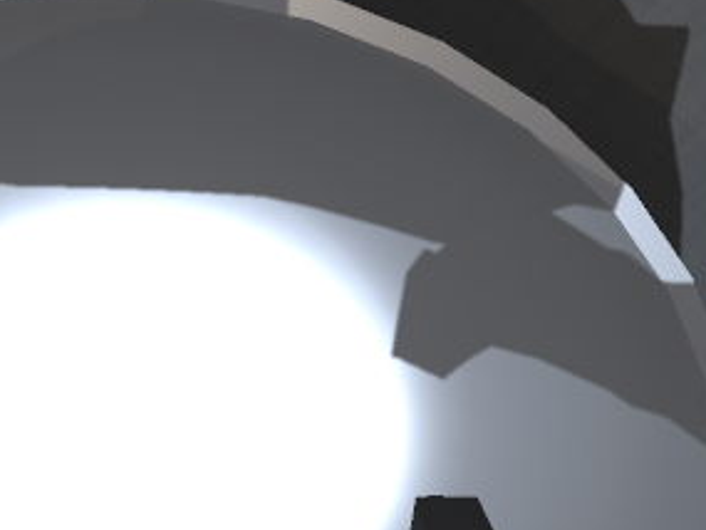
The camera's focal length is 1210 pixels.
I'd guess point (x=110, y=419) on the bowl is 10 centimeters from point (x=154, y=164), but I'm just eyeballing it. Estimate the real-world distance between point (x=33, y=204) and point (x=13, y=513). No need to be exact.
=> 6 centimeters.
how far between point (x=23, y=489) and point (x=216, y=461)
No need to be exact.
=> 3 centimeters.
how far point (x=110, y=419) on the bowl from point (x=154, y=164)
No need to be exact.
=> 5 centimeters.
